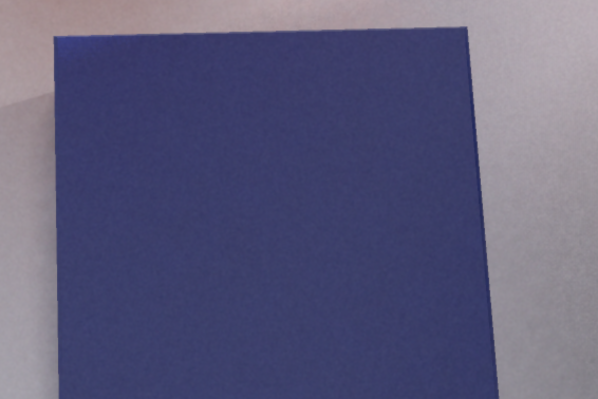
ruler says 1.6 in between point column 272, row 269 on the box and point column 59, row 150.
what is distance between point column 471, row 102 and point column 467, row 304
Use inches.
roughly 1.5 in
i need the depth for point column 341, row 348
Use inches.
roughly 18.4 in
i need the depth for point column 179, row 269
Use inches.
roughly 18.6 in
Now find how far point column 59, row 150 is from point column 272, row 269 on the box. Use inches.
1.6 in
